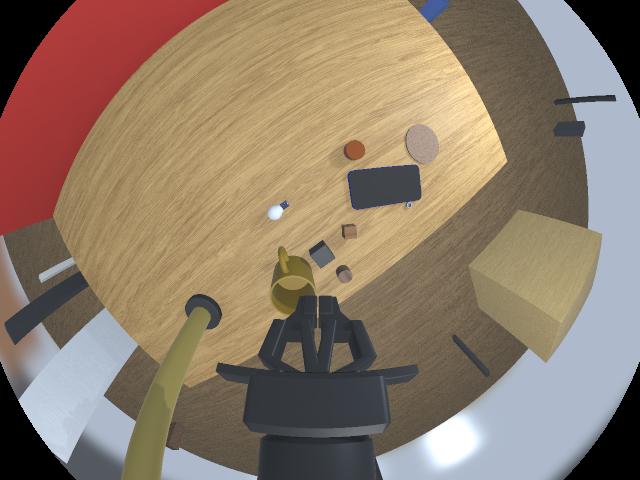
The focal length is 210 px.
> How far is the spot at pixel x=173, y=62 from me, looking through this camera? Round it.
0.27 meters or so.
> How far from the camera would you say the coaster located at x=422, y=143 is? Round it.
I'd estimate 0.39 meters.
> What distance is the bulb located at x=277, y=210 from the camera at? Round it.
Depth: 0.37 meters.
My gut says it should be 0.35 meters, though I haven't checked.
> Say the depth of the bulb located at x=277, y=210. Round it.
The depth is 0.37 meters.
